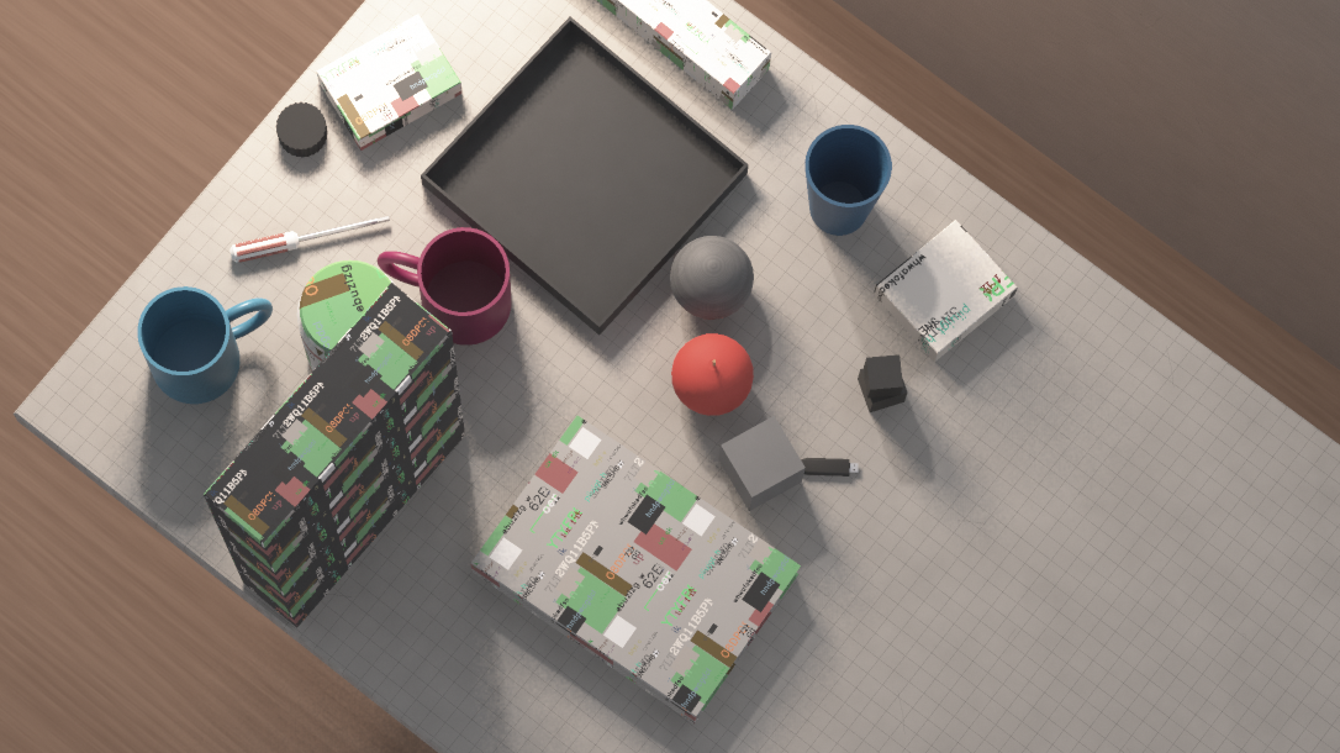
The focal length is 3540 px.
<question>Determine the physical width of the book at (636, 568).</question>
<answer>0.5 feet</answer>
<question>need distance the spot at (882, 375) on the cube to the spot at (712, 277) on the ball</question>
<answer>0.5 feet</answer>
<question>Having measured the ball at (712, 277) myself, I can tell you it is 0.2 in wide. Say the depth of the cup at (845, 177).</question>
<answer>9.4 feet</answer>
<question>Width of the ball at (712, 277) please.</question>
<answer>0.2 in can't be right. It looks like about 0.2 feet.</answer>
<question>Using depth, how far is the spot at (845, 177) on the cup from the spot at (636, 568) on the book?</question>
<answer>1.2 feet</answer>
